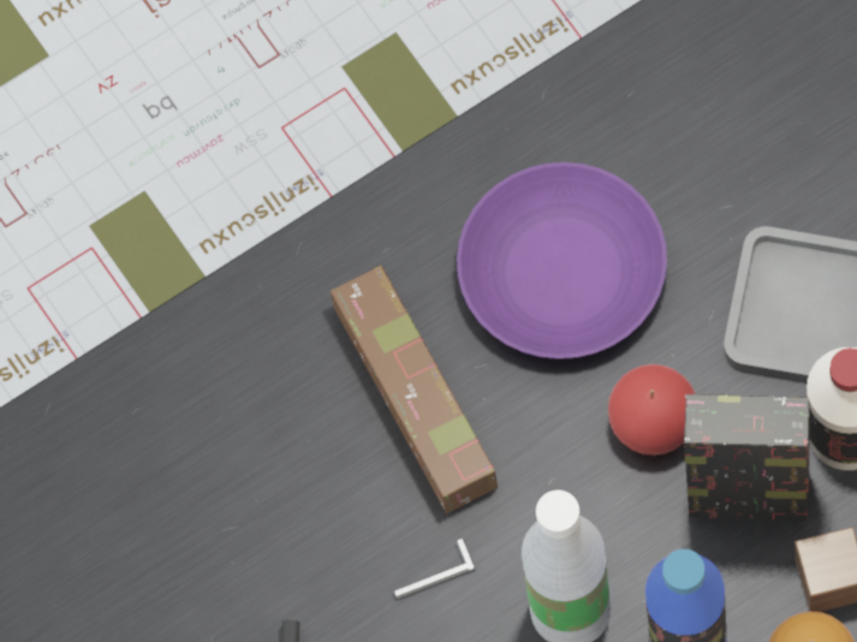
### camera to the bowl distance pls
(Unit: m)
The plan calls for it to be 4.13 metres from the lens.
4.07

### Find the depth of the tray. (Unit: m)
4.05

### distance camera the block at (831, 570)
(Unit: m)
3.94

